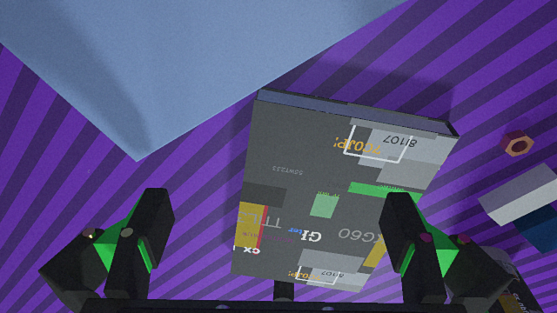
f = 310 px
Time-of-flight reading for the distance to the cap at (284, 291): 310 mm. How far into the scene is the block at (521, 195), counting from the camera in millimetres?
Depth: 226 mm.
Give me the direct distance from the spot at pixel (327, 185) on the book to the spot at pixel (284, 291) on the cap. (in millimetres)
Straight line: 146 mm.
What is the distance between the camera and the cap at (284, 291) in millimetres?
310 mm, as you mentioned.
